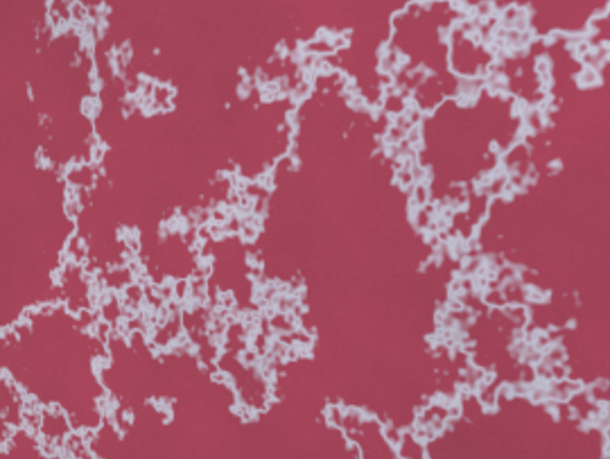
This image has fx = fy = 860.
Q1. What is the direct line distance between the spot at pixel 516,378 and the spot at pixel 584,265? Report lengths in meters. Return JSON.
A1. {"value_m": 0.026}

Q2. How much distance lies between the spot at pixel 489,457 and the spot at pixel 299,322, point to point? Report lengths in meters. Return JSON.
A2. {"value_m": 0.05}

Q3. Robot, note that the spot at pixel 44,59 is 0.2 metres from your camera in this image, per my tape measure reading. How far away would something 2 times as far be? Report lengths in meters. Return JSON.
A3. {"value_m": 0.4}

